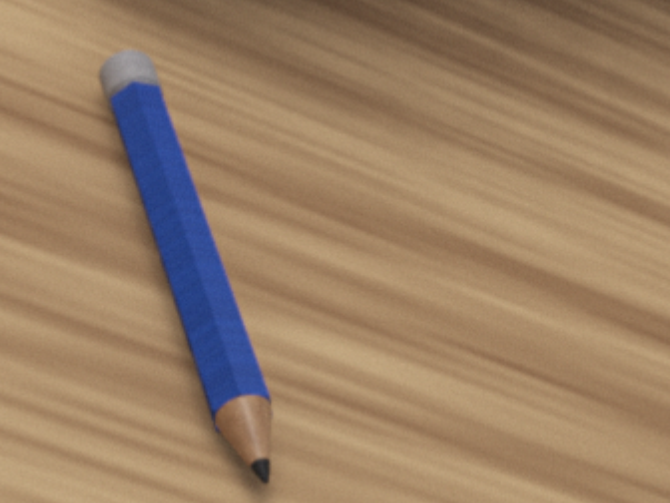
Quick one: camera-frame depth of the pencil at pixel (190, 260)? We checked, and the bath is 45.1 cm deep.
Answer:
24.4 cm
